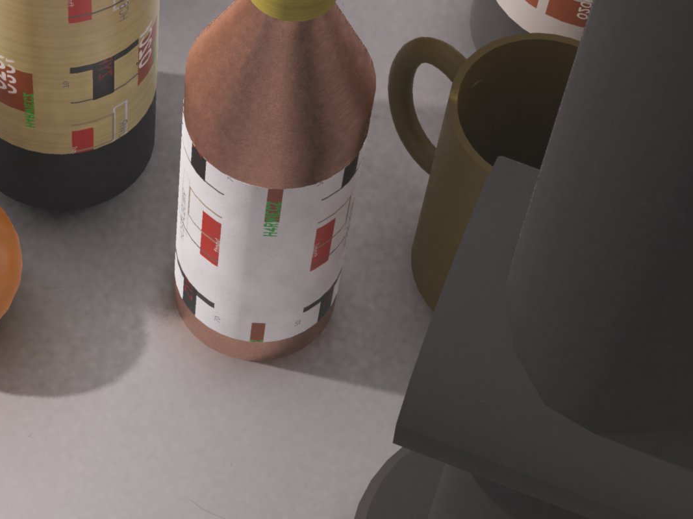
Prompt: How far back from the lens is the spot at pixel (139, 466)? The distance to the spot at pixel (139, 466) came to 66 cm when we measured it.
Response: 66 cm

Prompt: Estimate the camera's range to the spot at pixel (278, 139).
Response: 57.6 cm

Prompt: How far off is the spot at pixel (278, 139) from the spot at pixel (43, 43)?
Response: 9.8 cm

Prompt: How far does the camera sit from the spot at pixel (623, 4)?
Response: 33.6 cm

